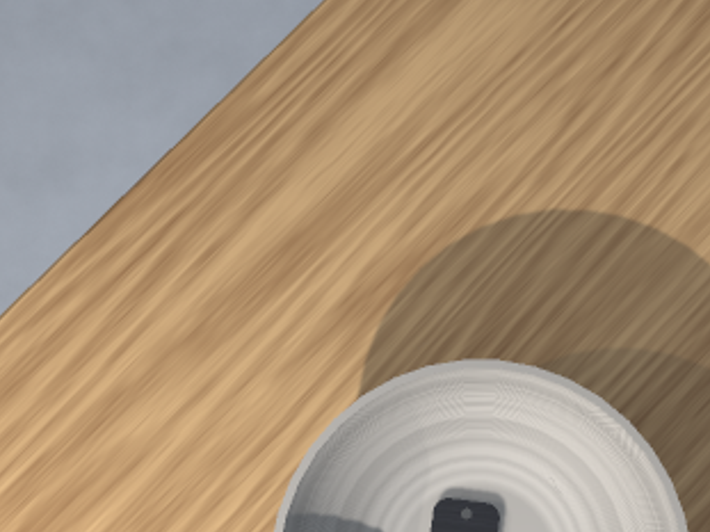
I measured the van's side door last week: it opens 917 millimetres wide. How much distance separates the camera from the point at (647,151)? 482 millimetres
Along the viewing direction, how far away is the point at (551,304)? 473 millimetres
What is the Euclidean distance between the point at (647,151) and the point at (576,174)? 30 millimetres
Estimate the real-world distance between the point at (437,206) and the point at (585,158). 62 millimetres
